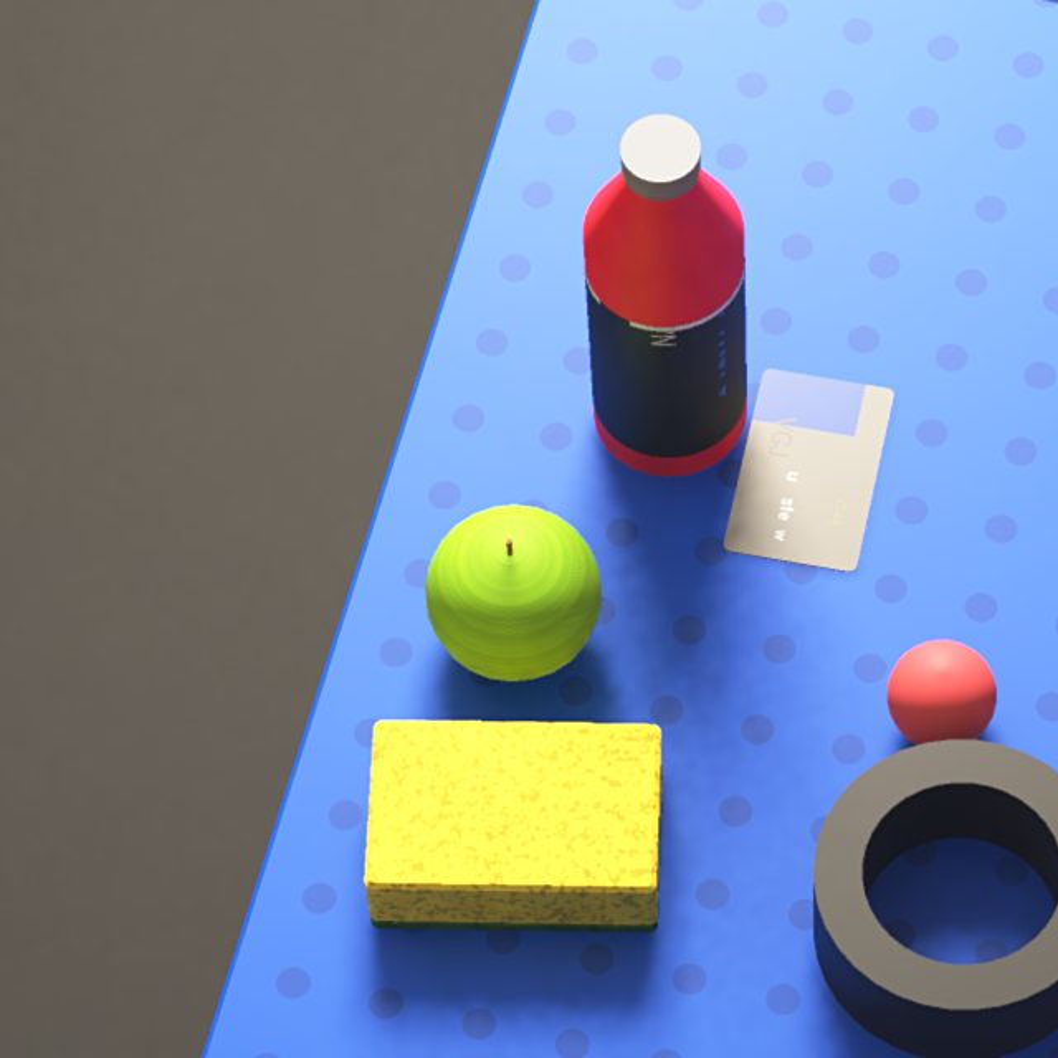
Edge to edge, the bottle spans 0.2 ft.
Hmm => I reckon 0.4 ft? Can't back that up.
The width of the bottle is 0.2 ft.
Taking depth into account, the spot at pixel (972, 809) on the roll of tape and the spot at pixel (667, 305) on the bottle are 0.7 ft apart.
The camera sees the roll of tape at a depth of 7 ft.
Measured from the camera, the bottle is 6.9 ft away.
